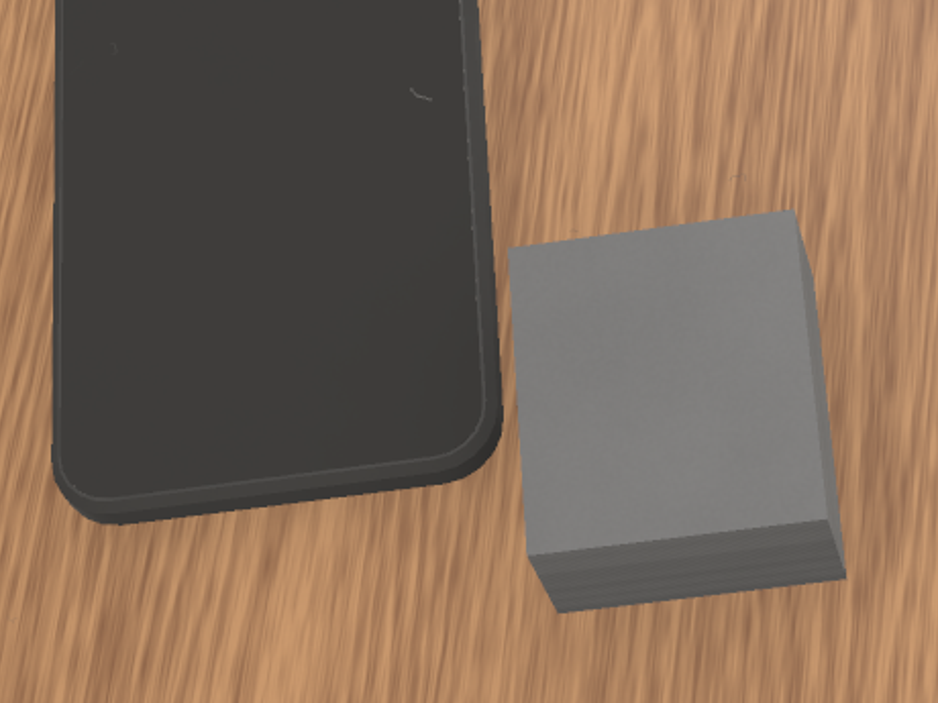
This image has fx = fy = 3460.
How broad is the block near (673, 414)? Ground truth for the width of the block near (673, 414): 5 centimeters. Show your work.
True span ~ 5.0 cm (as stated)
So the width is 5.0 cm.
